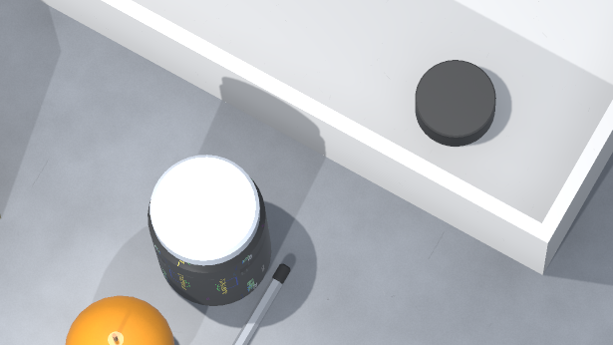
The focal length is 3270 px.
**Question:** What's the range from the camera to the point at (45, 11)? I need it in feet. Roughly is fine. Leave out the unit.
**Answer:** 6

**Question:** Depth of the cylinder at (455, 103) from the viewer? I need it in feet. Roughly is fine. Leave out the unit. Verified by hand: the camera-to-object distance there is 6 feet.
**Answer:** 6

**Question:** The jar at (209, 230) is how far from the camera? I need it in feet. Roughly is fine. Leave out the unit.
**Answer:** 6

